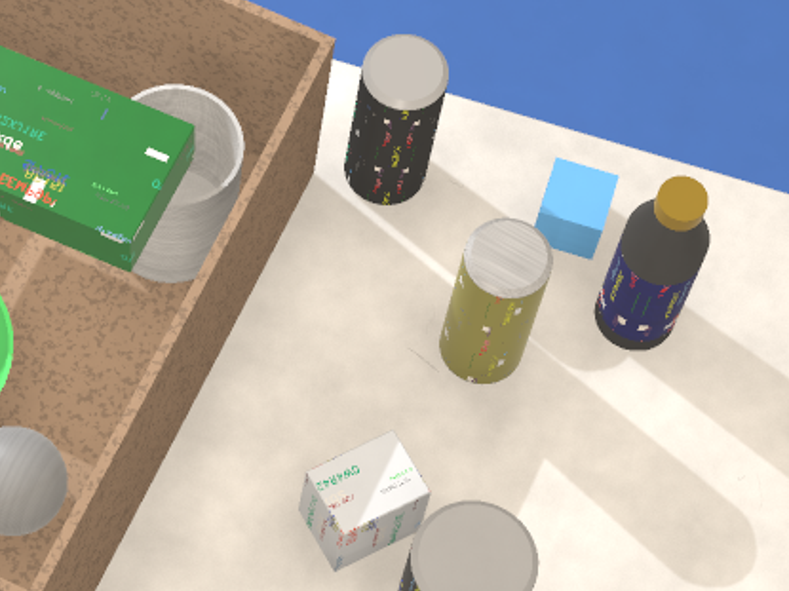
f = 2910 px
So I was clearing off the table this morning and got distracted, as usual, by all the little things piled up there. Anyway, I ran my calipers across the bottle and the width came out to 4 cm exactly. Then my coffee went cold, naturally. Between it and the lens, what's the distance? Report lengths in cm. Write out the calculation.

Actual size ≈ 4.0 cm (from the question)
Edge pixels: (616, 247), (694, 278)
Size in the image = sqrt((694 - 616)^2 + (278 - 247)^2) = 84 px
Depth = focal length * actual size / size in the image = 2910 * 4.0 / 84 = 138.6 cm
